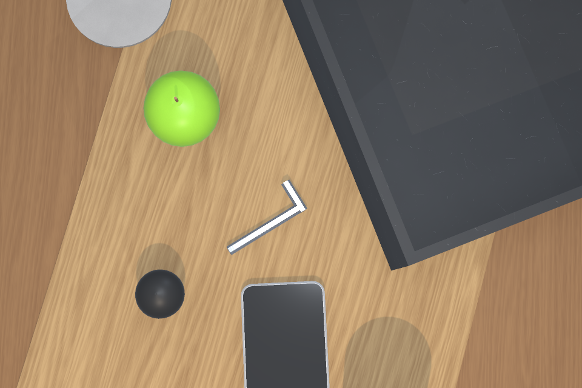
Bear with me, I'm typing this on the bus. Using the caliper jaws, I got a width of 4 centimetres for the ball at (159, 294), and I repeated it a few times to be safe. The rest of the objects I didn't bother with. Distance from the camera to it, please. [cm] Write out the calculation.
Actual size = 4.0 cm (as stated)
Edge pixels: (142, 311), (177, 276)
Size in pixels = √((177 − 142)² + (311 − 276)²) = 49 px
Focal length ≈ 860 px
Distance = focal length × actual size / size in pixels = 860 × 4.0 / 49 = 70.2 cm
